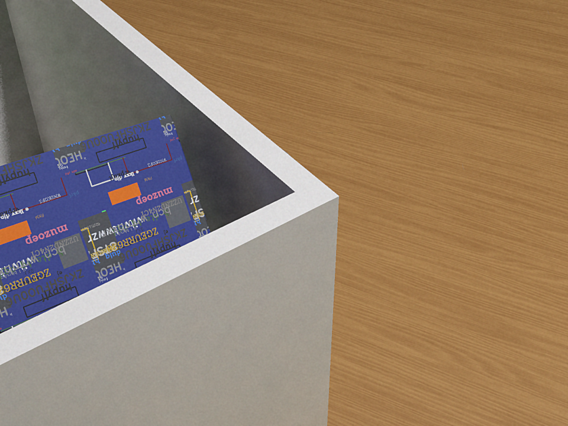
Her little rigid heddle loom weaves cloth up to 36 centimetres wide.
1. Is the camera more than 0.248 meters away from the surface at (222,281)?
Yes
